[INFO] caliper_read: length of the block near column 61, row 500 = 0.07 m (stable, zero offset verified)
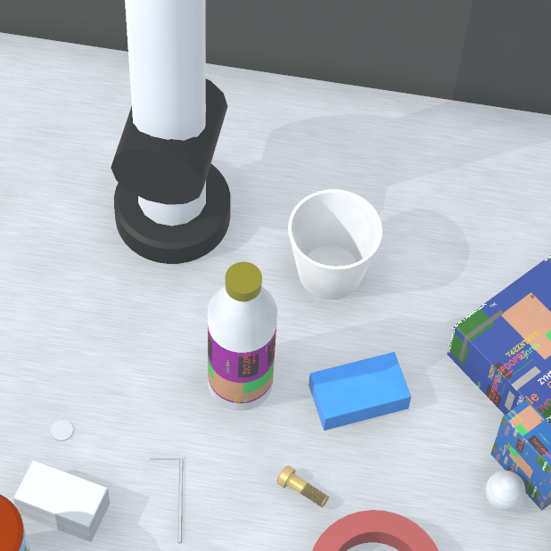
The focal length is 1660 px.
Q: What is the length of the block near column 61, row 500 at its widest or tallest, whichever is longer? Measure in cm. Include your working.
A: Physical size ~ 7.0 cm (your figure)
Answer: 7.0 cm
